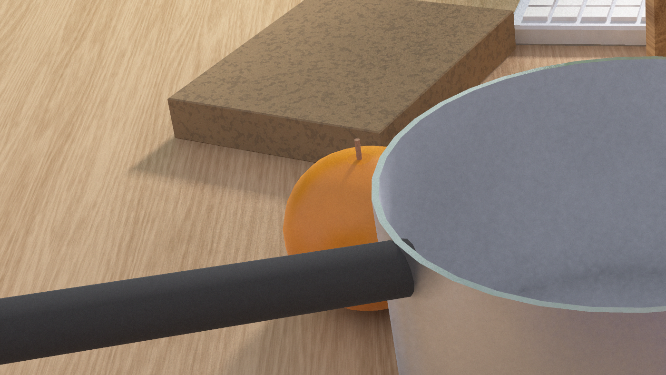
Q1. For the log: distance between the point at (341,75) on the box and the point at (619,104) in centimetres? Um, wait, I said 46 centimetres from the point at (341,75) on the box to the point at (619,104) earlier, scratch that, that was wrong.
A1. Approx. 25.5 centimetres

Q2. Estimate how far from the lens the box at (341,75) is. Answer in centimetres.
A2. Approx. 87.8 centimetres

